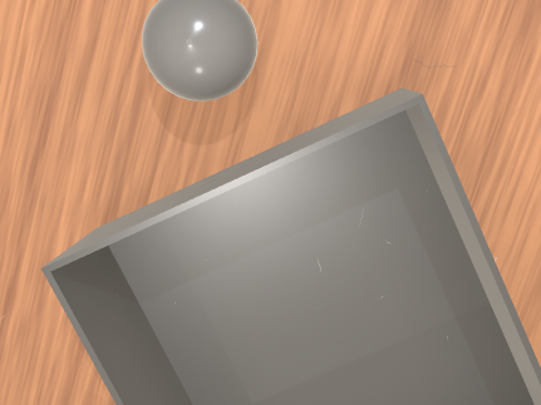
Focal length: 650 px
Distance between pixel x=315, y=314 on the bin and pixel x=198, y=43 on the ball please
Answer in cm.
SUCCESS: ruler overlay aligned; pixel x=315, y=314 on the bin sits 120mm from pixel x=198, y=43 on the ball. 12cm
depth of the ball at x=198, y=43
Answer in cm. roughly 21.1cm
